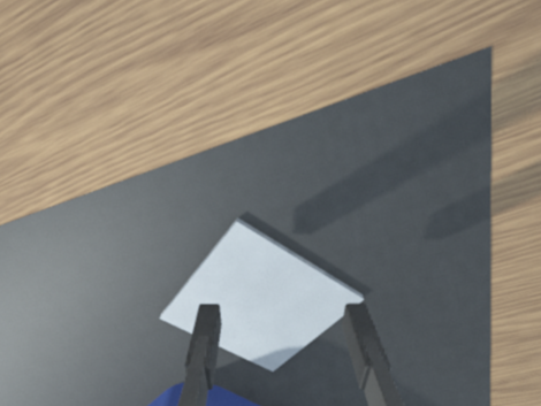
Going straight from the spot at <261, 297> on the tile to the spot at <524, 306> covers 6.7 inches.
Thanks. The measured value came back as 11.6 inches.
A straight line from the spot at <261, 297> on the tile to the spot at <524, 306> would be 11.6 inches long.
